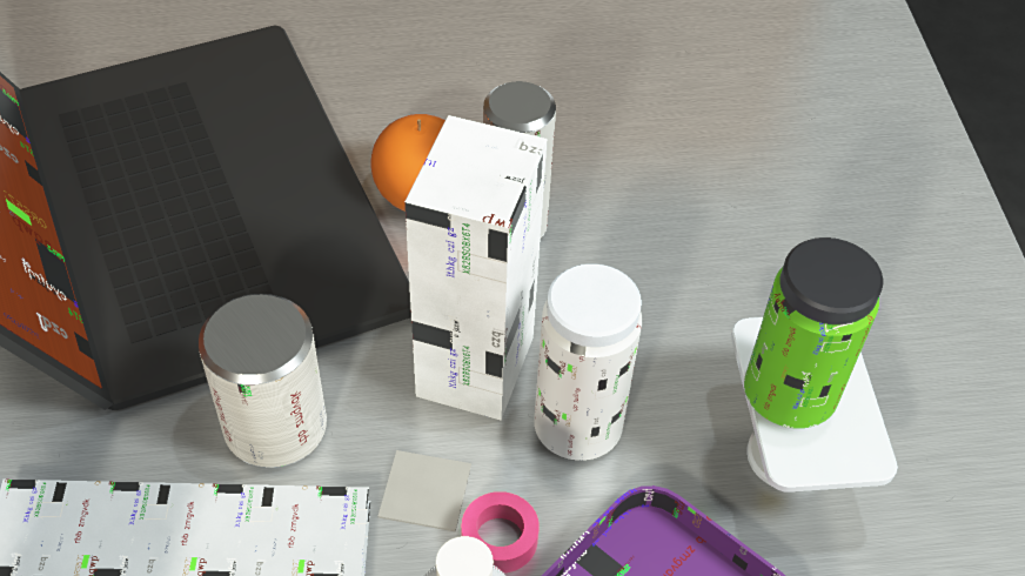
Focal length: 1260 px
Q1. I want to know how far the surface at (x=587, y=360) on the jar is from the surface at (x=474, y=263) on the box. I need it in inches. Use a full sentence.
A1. A straight line from the surface at (x=587, y=360) on the jar to the surface at (x=474, y=263) on the box would be 3.7 in long.

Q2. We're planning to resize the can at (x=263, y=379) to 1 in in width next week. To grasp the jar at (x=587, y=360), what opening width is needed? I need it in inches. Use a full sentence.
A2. The width of the jar at (x=587, y=360) is 2.4 in.

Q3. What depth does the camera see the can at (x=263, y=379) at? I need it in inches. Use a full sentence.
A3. Along the camera's viewing axis, the can at (x=263, y=379) is 31.7 in out.

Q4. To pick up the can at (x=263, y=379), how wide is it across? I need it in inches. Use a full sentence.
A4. For the can at (x=263, y=379), the width is 2.8 in.

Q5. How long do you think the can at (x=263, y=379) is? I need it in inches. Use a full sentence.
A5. The span of the can at (x=263, y=379) along its longest direction is 4.9 in.

